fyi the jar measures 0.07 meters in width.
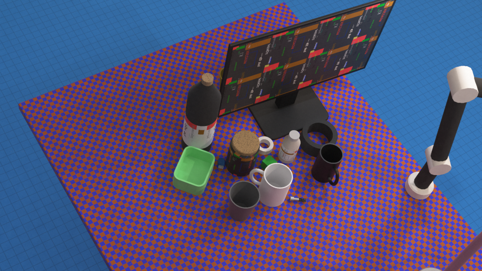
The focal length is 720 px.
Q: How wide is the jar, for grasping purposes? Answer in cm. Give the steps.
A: Actual size = 7.0 cm (from the question)
So the width is 7.0 cm.
